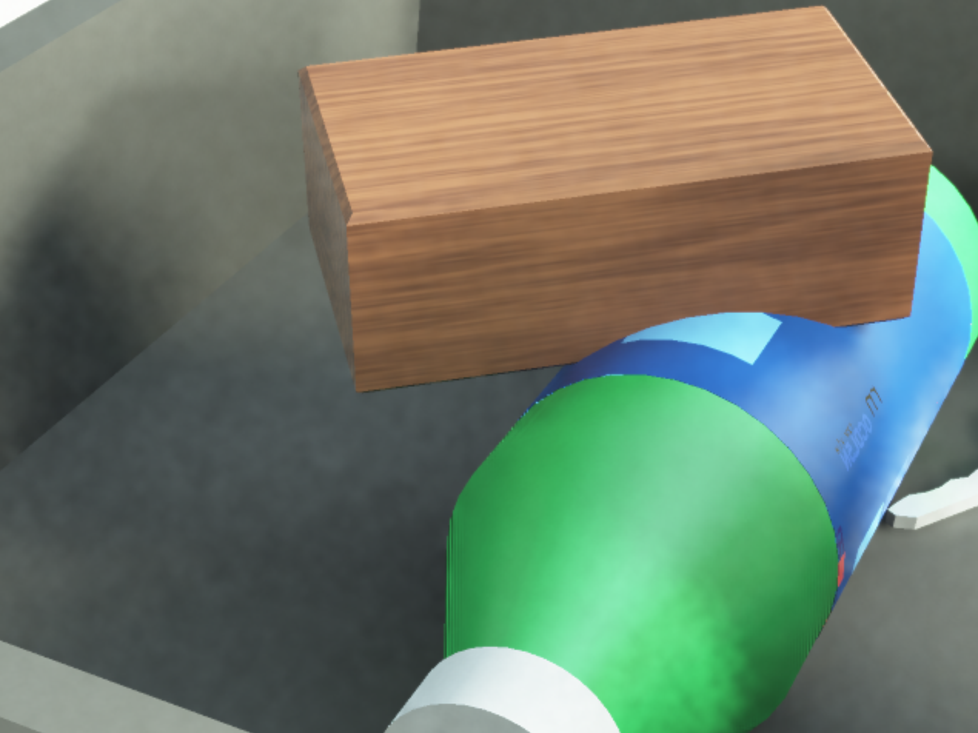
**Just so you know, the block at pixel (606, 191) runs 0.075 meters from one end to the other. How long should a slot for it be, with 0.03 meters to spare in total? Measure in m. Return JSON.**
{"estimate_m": 0.105}

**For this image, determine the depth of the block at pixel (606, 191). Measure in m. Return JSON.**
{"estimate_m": 0.247}

